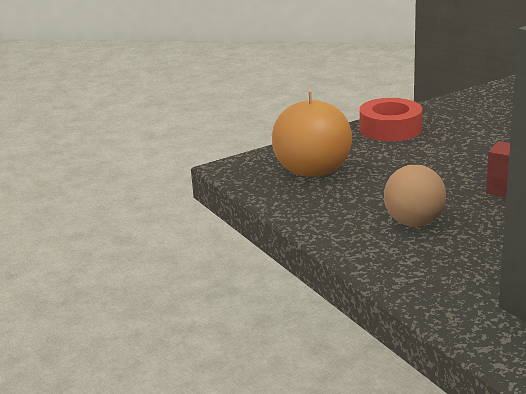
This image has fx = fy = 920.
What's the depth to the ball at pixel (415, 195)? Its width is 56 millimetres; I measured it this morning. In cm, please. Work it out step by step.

True size = 5.6 cm (from the question)
Endpoints: (384, 195), (445, 195)
Apparent size = 445 − 384 = 61 px
Distance = focal length × true size / apparent size = 920 × 5.6 / 61 = 84.5 cm
